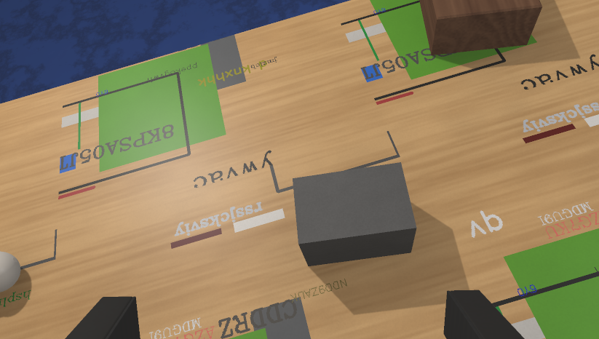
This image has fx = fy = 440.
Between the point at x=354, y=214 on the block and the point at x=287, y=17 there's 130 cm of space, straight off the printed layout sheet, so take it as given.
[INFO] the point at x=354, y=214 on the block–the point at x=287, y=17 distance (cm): 130
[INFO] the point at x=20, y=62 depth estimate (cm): 146.3
